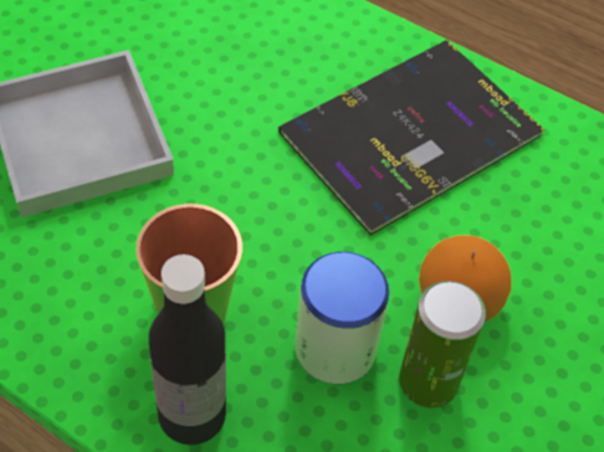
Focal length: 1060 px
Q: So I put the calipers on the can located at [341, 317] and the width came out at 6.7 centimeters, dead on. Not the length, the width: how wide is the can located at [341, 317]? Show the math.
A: True span ~ 6.7 cm (from the question)
So the width is 6.7 cm.
